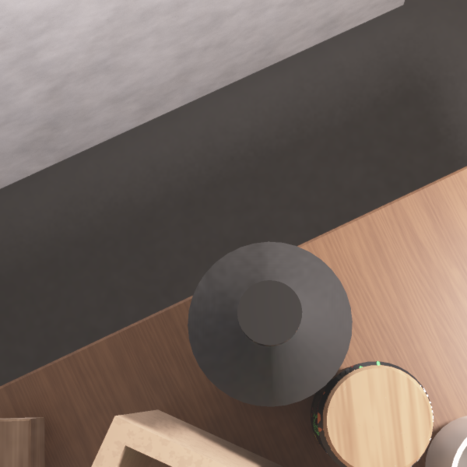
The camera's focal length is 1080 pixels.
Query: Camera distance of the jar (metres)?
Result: 0.65 metres
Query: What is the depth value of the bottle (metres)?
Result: 0.497 metres
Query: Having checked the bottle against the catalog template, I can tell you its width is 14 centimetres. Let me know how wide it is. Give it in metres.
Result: 0.14 metres
